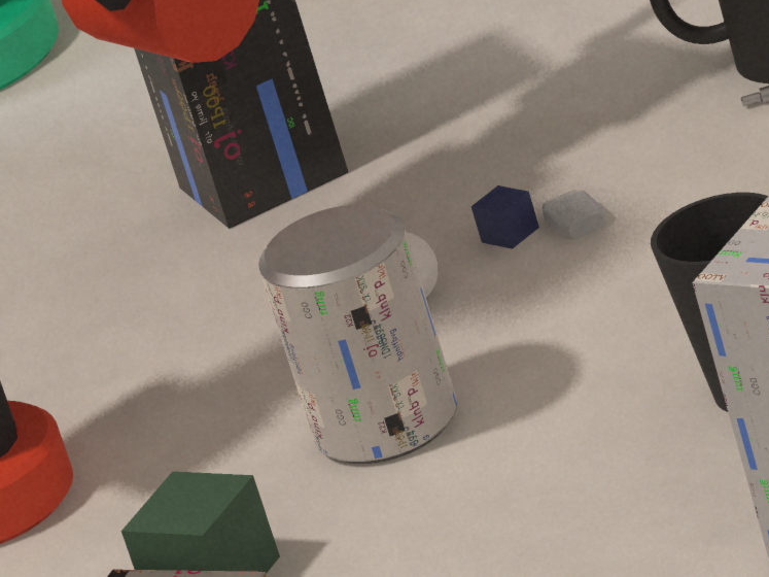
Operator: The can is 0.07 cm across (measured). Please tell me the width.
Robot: I think there's been a mix-up: it looks like 0.07 m, not 0.07 cm.
